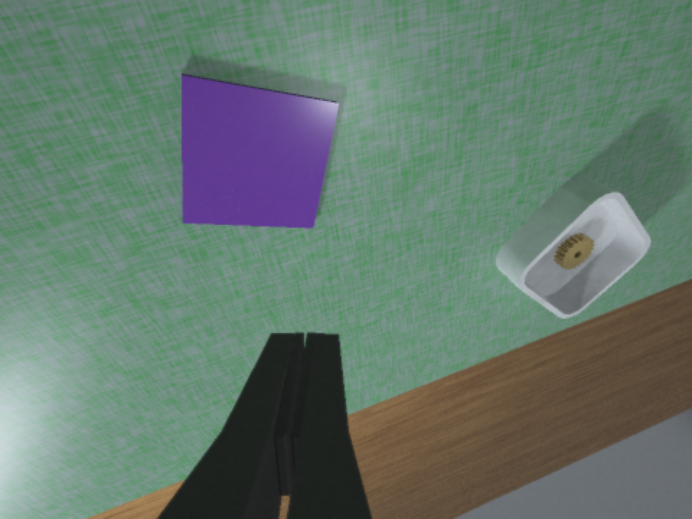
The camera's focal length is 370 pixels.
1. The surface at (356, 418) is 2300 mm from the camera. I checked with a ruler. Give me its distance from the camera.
2300 mm
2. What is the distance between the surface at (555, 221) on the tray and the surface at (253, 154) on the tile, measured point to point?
approx. 325 mm
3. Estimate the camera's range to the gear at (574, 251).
approx. 470 mm
